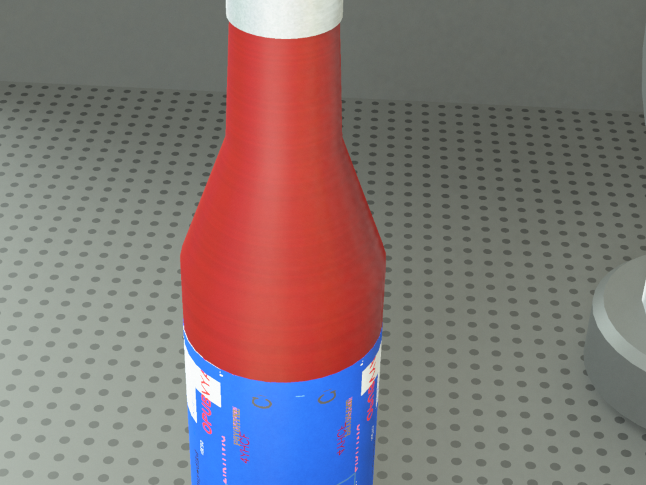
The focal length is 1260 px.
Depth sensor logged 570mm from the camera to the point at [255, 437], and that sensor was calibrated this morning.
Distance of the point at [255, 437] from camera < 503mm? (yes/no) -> No
